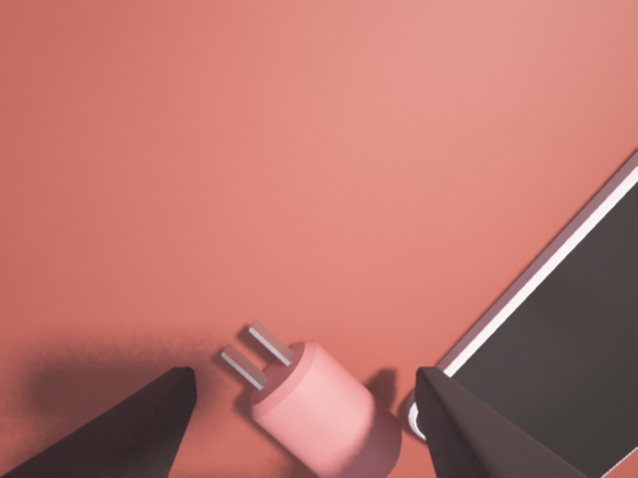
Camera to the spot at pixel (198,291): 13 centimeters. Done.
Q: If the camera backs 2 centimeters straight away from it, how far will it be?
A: 15 centimeters
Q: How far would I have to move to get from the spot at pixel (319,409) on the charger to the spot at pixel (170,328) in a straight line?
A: 6 centimeters
